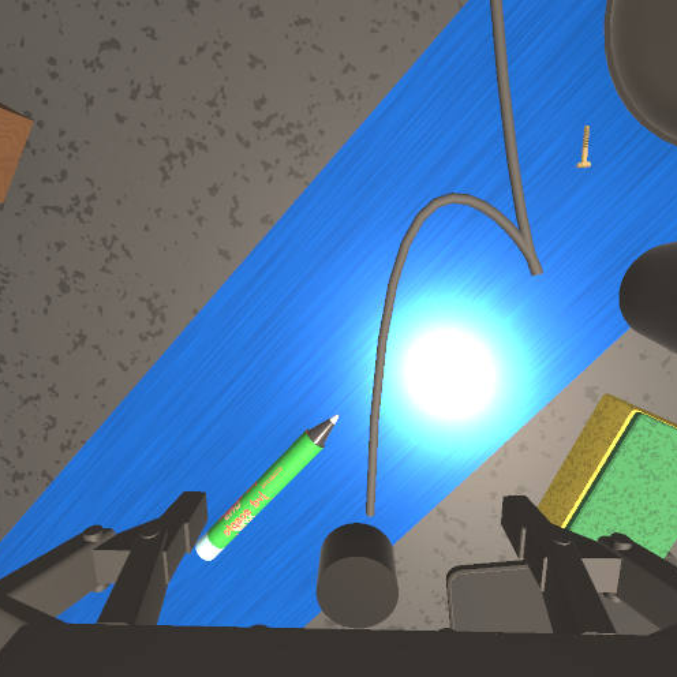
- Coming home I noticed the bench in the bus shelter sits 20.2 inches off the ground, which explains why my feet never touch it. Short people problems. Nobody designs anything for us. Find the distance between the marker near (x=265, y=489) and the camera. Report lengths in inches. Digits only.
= 11.6
